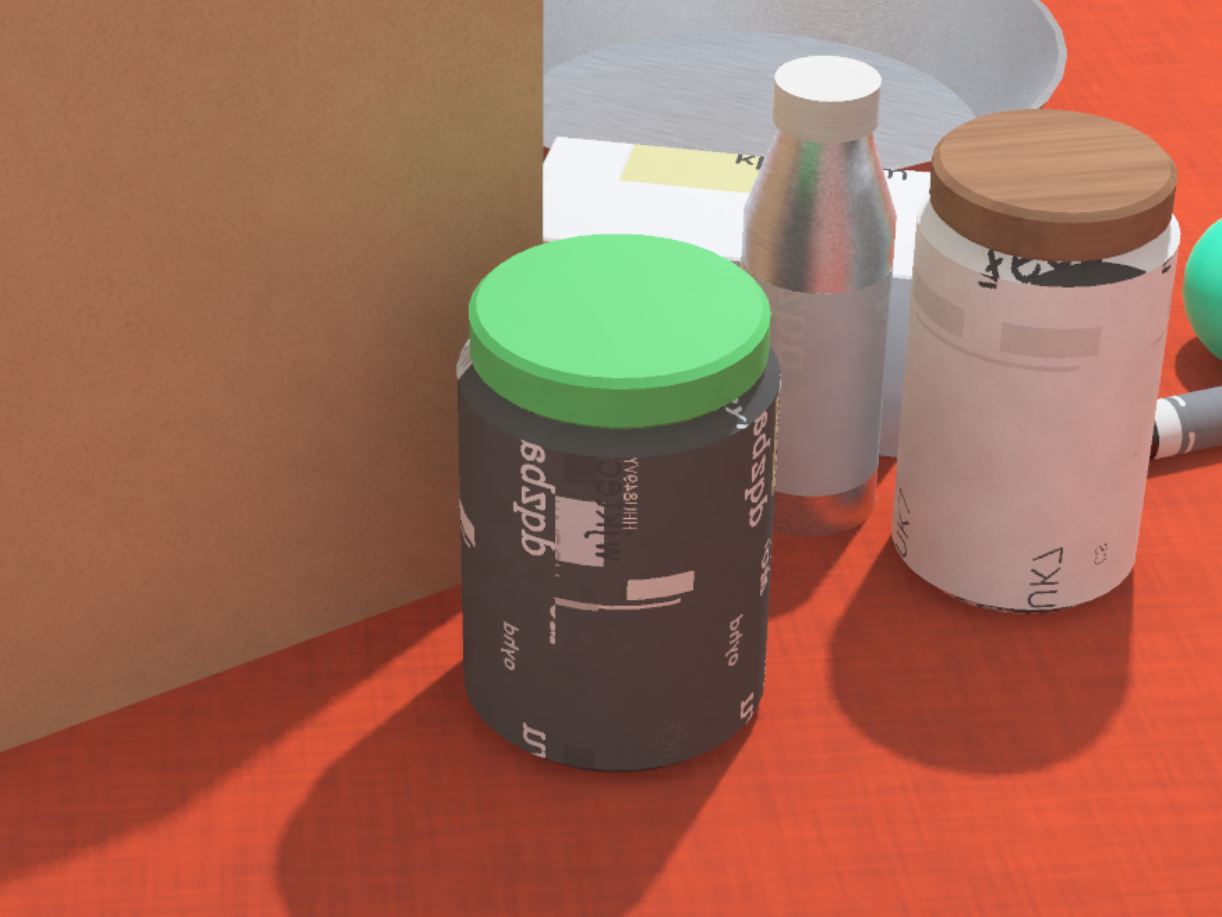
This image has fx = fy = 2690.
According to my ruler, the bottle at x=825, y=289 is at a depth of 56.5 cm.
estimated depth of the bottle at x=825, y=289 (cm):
56.5
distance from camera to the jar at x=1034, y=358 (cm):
53.5
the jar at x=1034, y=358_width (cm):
5.1
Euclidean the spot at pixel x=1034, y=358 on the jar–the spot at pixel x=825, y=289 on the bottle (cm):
5
